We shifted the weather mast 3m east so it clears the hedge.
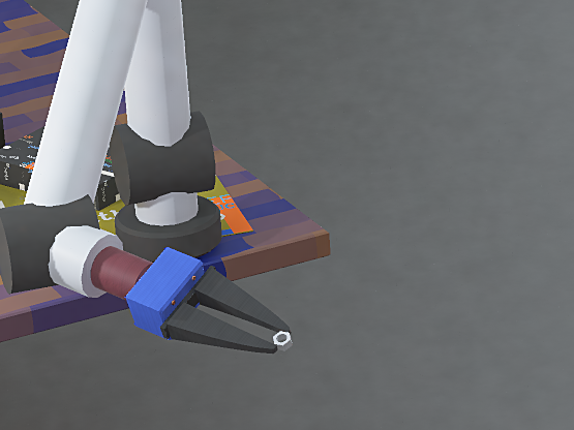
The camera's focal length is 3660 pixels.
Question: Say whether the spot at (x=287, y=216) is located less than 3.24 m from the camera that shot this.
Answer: no

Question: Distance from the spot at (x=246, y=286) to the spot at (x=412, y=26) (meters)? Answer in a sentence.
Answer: The vector from the spot at (x=412, y=26) to the spot at (x=246, y=286) has a length of 1.07 m.

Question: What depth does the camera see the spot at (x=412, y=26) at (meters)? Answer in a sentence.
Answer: Seen from the camera, the spot at (x=412, y=26) lies at a depth of 6.36 m.

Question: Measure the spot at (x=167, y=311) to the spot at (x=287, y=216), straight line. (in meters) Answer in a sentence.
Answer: The vector from the spot at (x=167, y=311) to the spot at (x=287, y=216) has a length of 0.46 m.

